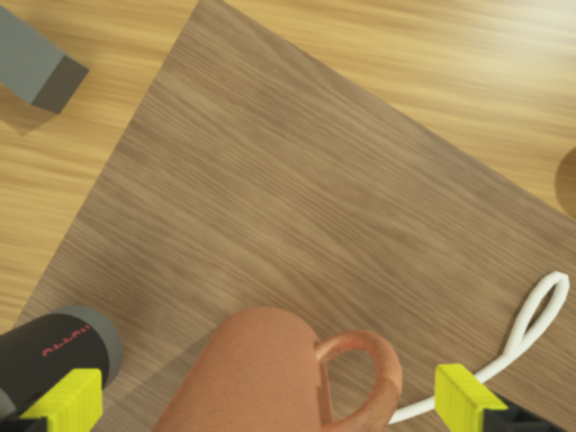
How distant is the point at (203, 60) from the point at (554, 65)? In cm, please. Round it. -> 21 cm.
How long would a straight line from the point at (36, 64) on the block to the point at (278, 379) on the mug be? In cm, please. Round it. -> 21 cm.
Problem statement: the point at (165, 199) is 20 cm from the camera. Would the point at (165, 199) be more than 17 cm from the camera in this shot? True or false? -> True.
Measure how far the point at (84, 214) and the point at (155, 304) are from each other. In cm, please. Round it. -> 7 cm.
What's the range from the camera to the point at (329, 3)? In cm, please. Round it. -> 19 cm.
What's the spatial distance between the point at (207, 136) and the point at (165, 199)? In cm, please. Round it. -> 5 cm.
